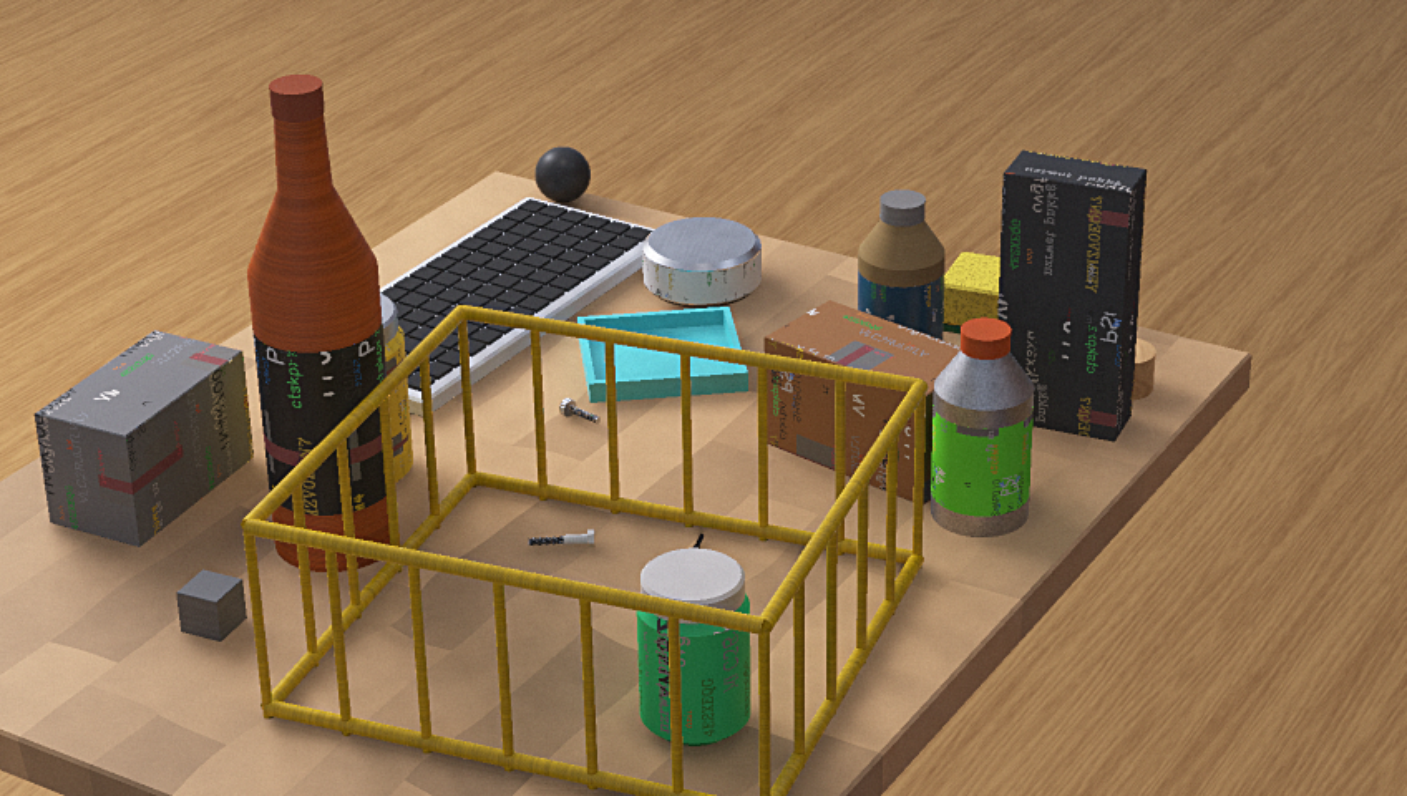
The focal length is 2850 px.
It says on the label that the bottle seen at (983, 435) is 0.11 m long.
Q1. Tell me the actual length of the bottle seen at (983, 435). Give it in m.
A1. 0.11

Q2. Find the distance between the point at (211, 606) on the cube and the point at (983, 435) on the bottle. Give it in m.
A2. 0.38

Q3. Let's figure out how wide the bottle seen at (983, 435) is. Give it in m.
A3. 0.05

